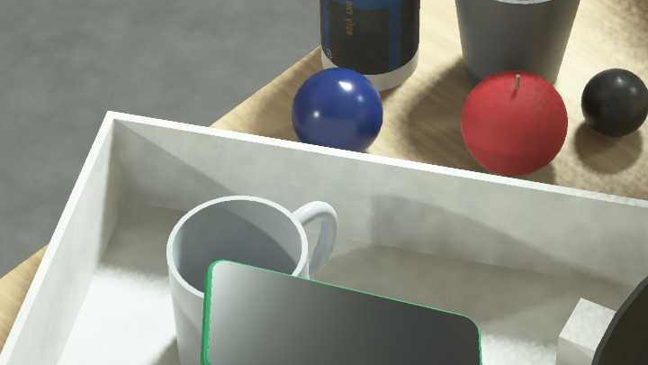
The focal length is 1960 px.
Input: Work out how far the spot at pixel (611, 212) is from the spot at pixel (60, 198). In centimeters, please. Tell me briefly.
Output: That's roughly 138.4 cm.
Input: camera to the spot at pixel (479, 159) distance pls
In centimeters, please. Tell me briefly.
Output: About 118.7 cm.
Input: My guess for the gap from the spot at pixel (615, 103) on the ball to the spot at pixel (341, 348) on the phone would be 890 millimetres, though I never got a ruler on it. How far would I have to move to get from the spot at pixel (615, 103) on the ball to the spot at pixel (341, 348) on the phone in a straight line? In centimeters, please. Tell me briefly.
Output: Roughly 28.4 cm in a straight line.
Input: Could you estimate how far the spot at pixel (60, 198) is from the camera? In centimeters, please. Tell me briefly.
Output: Looks like 239.5 cm.
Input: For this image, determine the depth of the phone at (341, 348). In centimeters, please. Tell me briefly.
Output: The depth is 101.2 cm.
